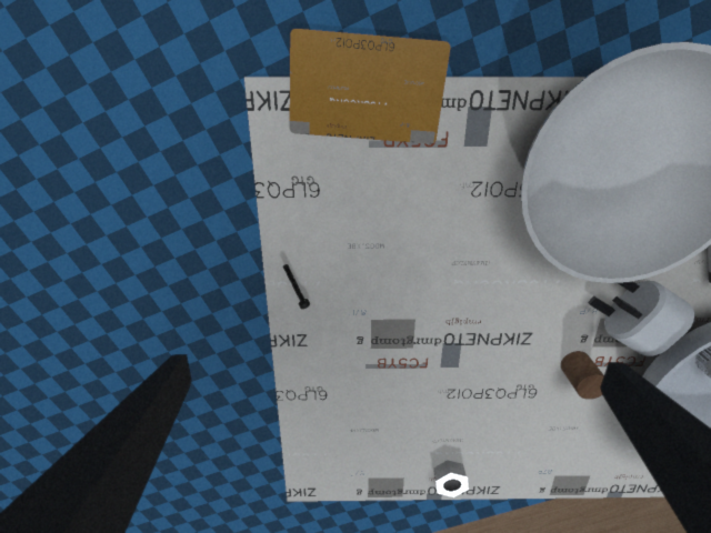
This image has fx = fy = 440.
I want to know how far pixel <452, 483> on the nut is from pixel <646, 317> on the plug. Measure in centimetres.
I get 21.2 centimetres.
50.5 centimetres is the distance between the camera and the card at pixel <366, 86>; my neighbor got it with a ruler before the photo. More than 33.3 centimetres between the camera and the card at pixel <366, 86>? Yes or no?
yes
